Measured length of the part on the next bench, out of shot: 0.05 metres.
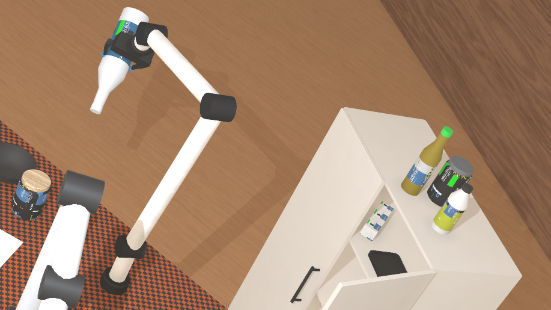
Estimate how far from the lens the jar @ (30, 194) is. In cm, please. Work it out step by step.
Actual span: about 13.4 cm
Edge pixels: (22, 217), (40, 170)
Span in pixels = sqrt((40 - 22)^2 + (217 - 170)^2) = 50 px
Focal length: about 1070 px
Distance = focal length * actual span / span in pixels = 1070 * 13.4 / 50 = 286.8 cm
